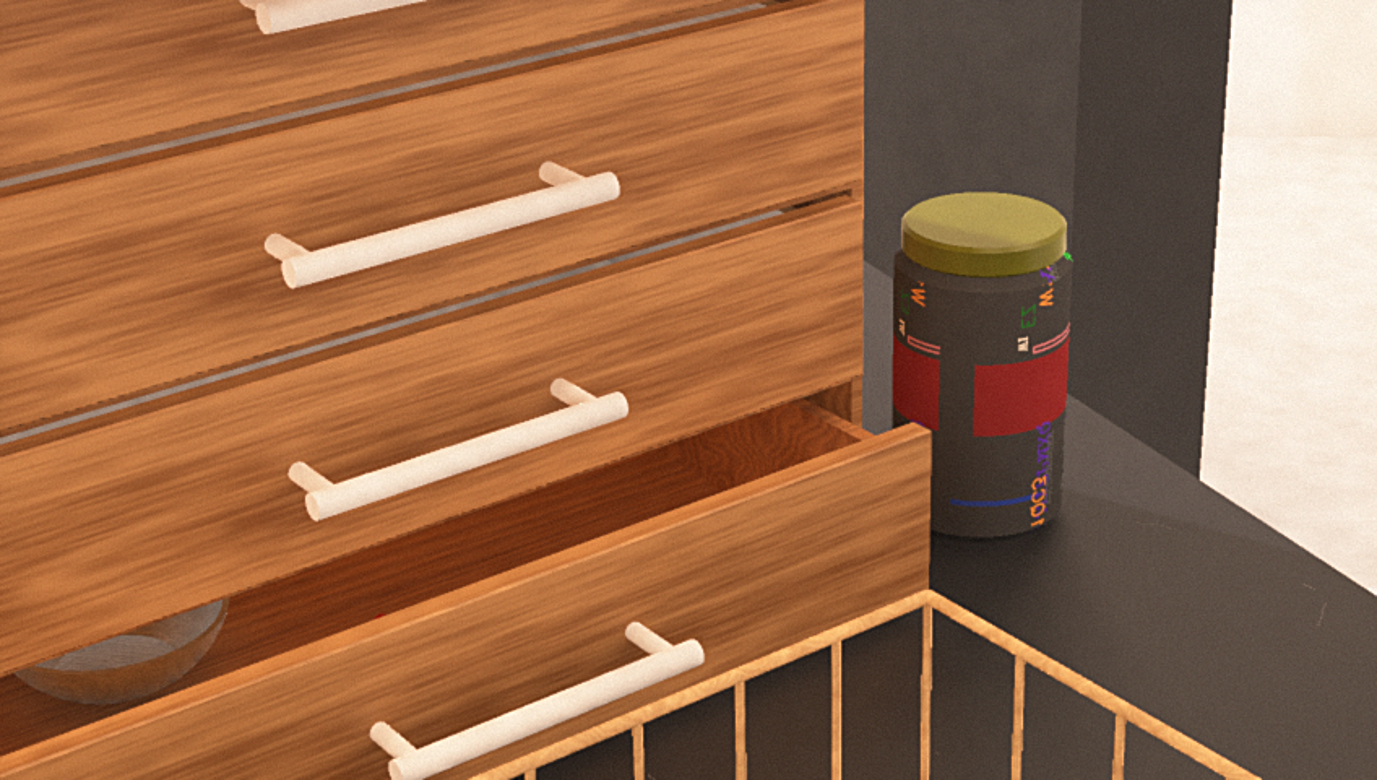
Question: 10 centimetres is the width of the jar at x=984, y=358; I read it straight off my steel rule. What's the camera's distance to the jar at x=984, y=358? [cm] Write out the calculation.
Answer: True size = 10.0 cm, as given
Opposite edges: (894, 366), (1067, 368)
Size in pixels = √((1067 − 894)² + (368 − 366)²) = 173 px
Focal length ≈ 2450 px
Depth = focal length × true size / size in pixels = 2450 × 10.0 / 173 = 141.6 cm
